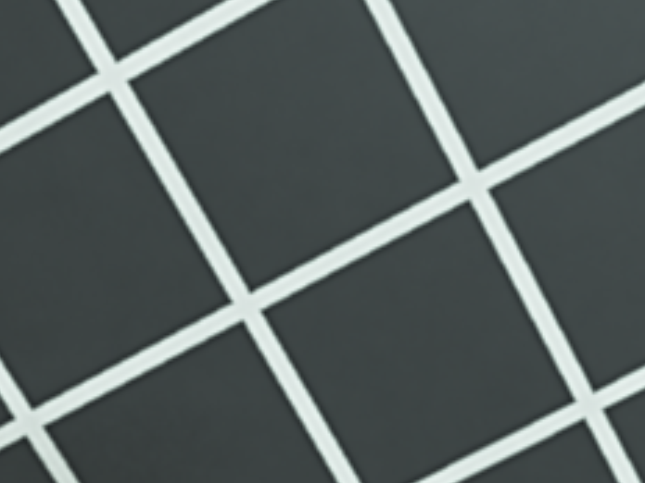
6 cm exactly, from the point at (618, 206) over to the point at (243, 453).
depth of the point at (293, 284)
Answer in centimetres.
13.4 centimetres
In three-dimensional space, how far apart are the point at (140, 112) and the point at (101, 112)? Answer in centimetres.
0.5 centimetres
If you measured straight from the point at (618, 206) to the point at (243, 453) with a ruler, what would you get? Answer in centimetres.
6 centimetres
